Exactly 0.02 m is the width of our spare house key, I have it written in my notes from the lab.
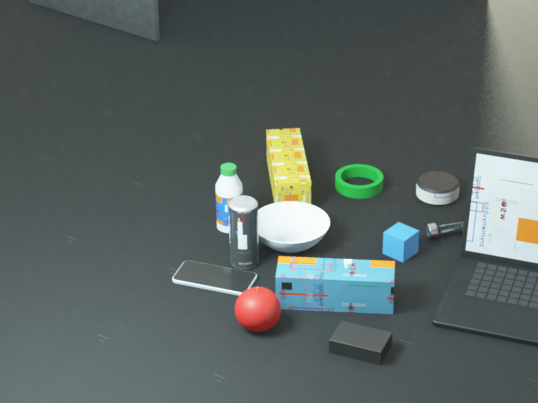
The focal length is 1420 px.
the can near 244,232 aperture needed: 0.05 m.
